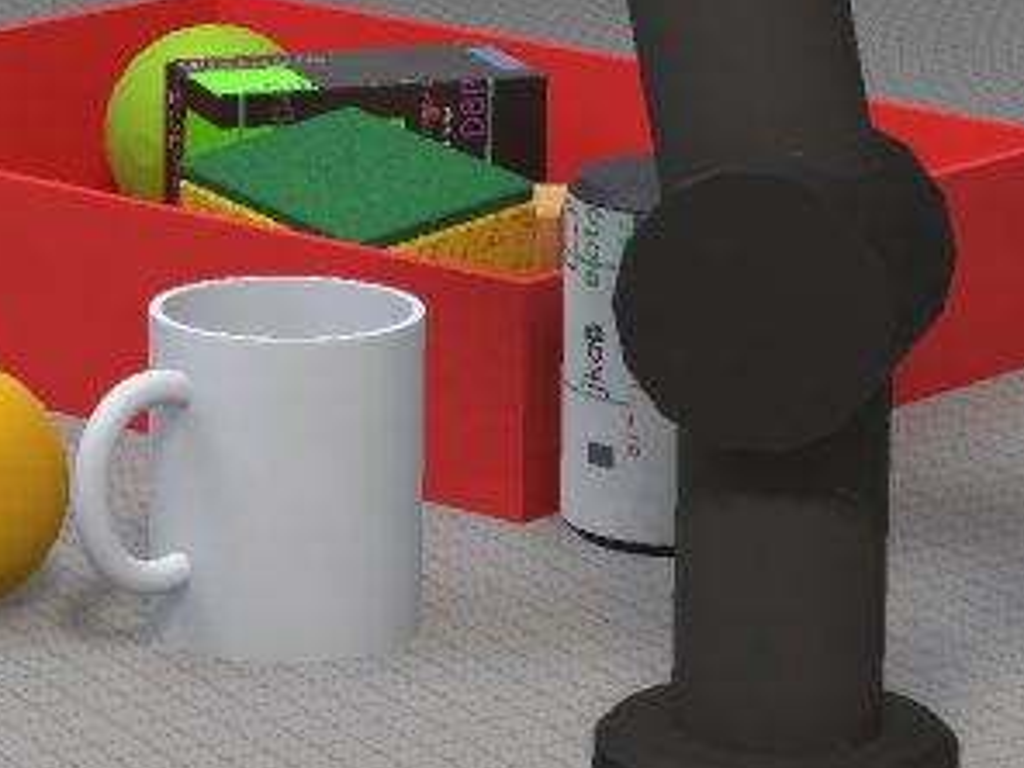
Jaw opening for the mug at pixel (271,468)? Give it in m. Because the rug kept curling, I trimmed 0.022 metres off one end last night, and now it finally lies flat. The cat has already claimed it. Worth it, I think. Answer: Roughly 0.1 metres.
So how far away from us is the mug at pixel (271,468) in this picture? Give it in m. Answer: It's about 1.6 metres away.
